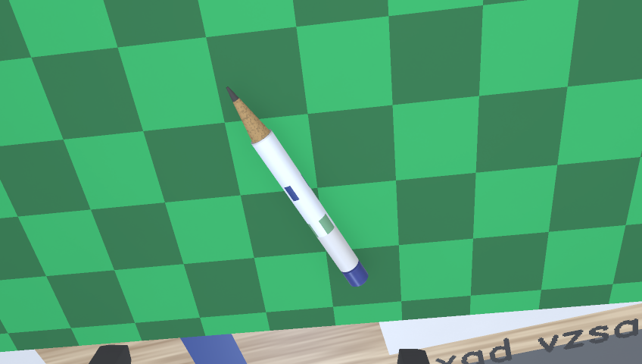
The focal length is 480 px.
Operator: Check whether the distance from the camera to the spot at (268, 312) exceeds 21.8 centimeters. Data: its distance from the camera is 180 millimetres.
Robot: no
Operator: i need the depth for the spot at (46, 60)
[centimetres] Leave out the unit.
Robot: 13.6
